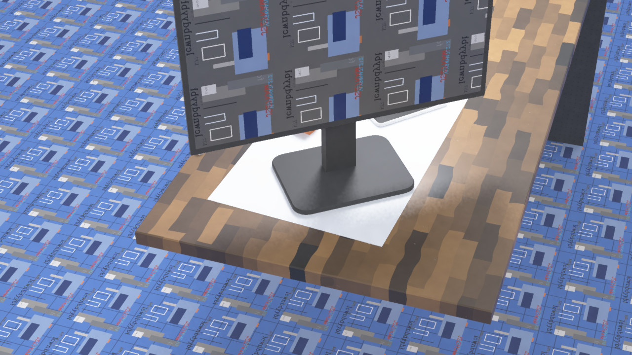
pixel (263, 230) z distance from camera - 5.9 ft.
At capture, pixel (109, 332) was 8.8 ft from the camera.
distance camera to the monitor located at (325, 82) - 5.8 ft.
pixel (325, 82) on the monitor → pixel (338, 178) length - 0.6 ft.
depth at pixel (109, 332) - 8.8 ft.
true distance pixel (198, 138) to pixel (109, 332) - 3.5 ft.
